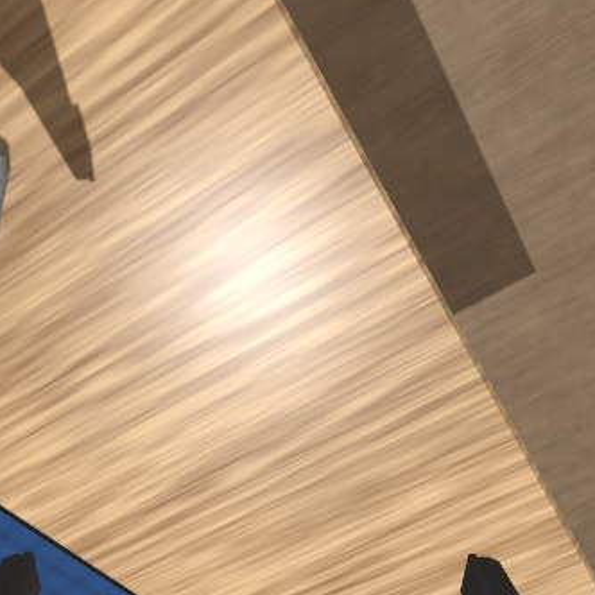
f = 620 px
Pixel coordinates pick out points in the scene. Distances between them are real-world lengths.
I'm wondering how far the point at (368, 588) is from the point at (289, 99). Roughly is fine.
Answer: 9 inches.
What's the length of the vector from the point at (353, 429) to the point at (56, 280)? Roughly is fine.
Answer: 5 inches.
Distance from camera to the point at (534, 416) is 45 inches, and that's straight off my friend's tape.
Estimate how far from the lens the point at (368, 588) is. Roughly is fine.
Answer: 12 inches.
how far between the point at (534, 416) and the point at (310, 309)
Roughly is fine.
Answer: 40 inches.
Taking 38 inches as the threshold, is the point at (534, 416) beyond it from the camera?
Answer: Yes.
